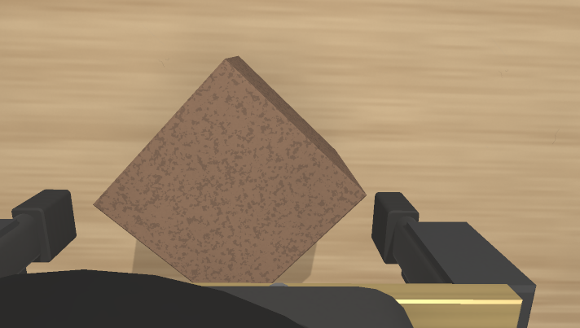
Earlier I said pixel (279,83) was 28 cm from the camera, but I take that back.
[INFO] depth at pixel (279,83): 22 cm
